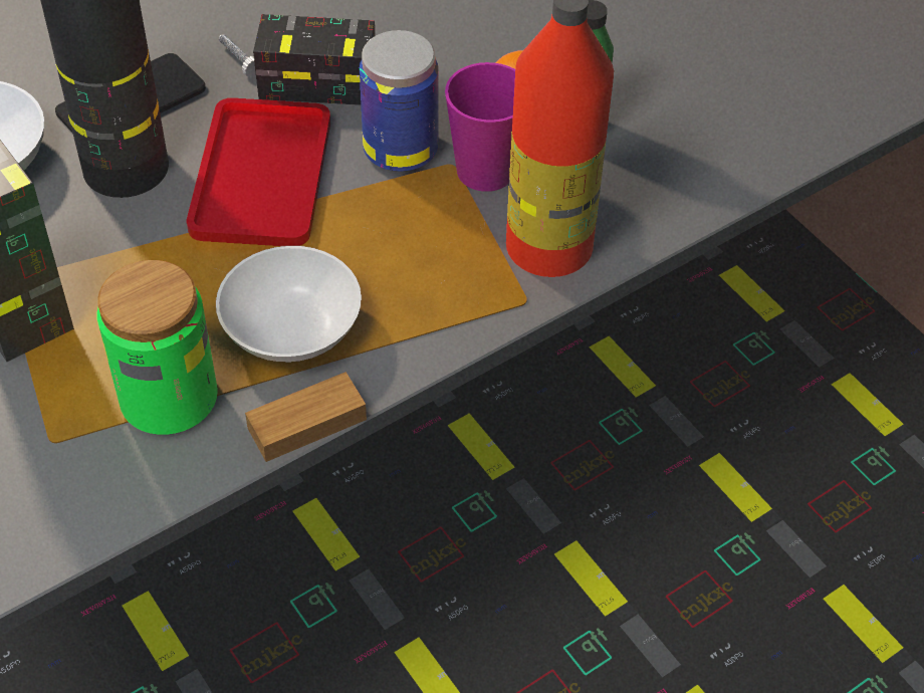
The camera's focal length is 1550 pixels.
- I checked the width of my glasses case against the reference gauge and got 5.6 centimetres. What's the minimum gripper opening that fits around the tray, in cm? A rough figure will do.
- About 13 centimetres
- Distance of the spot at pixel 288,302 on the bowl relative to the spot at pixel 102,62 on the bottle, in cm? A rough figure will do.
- About 28 centimetres
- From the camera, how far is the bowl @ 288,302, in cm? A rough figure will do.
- About 149 centimetres
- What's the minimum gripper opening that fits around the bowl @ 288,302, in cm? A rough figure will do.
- About 13 centimetres
